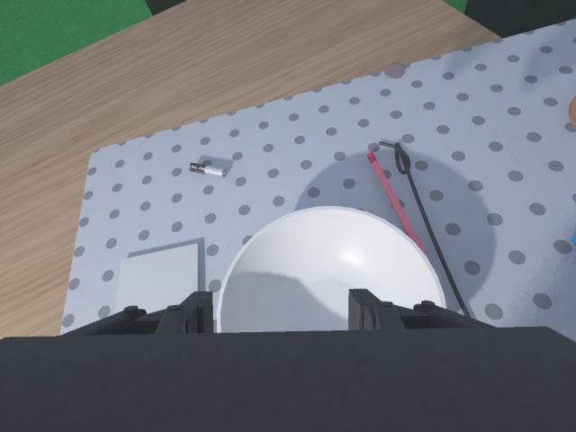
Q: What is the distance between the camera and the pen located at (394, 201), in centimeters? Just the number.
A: 31.3
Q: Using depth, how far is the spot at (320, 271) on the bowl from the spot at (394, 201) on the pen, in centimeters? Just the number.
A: 9.7
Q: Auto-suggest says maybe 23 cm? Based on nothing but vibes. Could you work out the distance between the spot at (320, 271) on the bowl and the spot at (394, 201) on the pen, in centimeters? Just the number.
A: 9.7
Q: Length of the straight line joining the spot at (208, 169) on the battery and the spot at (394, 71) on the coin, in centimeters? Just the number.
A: 25.4
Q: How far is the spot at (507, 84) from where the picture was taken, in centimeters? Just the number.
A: 36.5
